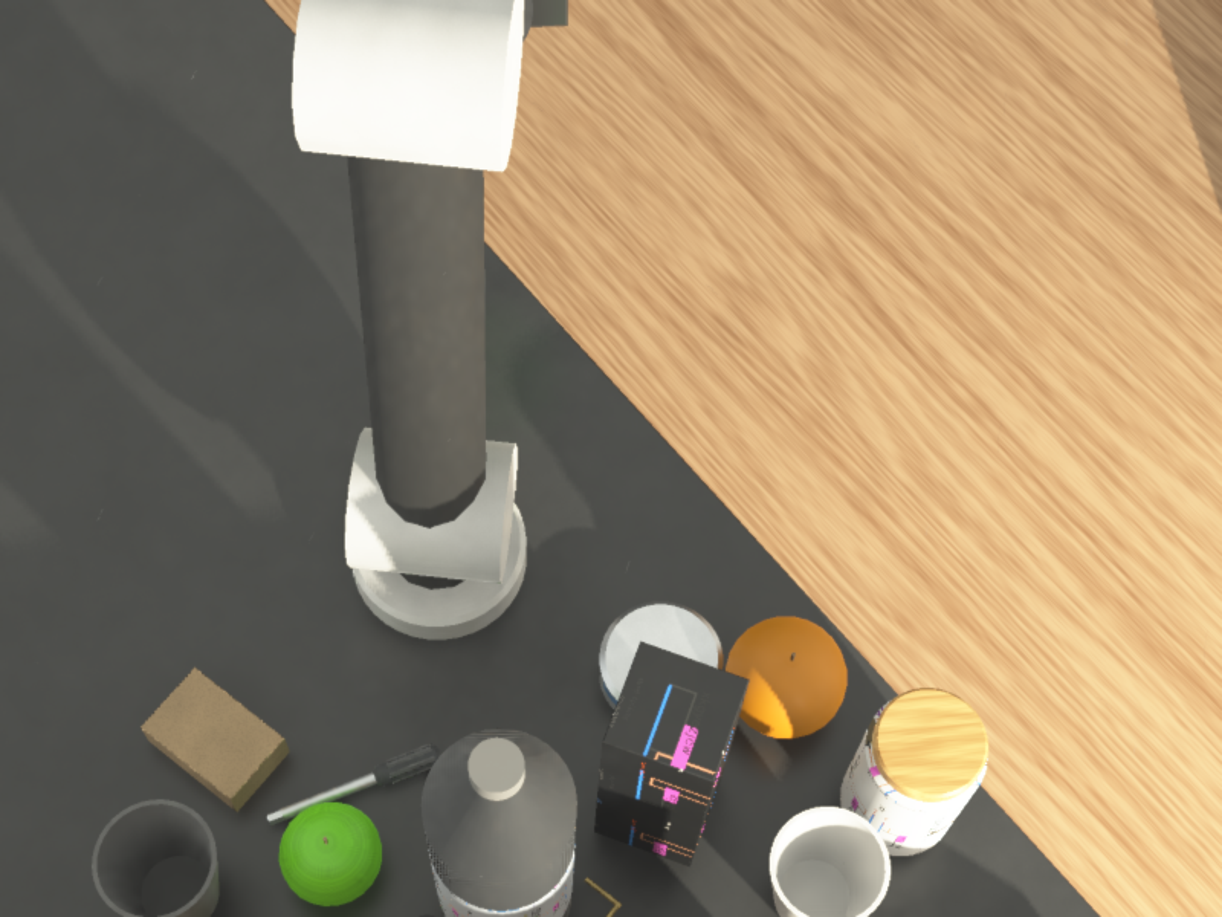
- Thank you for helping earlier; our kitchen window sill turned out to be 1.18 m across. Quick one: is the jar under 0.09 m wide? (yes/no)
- Yes.
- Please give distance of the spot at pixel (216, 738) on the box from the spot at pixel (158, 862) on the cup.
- About 0.09 m.
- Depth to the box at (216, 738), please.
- About 1.38 m.
